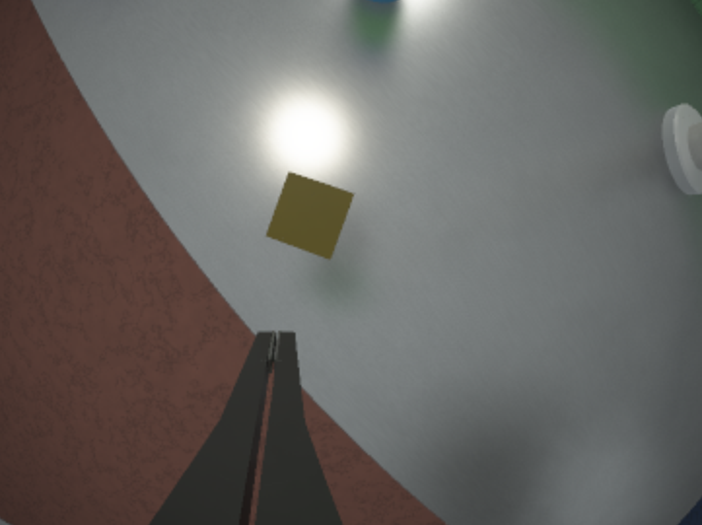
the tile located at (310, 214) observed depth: 8.5in
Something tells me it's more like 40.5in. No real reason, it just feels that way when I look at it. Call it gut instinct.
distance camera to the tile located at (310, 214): 8.5in
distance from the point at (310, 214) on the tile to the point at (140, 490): 63.2in
